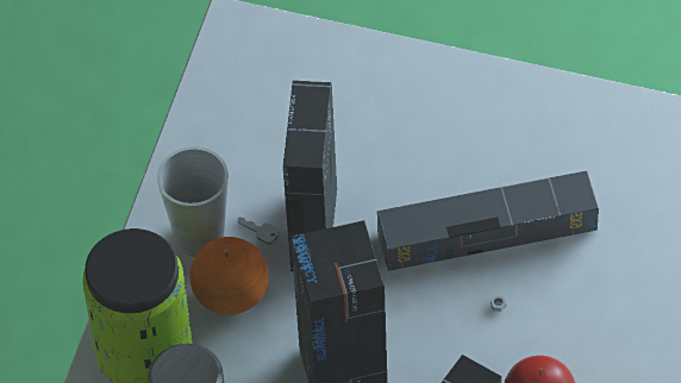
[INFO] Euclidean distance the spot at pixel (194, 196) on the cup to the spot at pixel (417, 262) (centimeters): 22
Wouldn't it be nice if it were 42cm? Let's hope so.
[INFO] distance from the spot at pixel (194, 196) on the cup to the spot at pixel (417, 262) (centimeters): 22
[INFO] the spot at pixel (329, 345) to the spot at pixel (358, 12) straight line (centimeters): 140
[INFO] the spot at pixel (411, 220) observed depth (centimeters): 302
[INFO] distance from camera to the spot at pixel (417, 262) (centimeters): 303
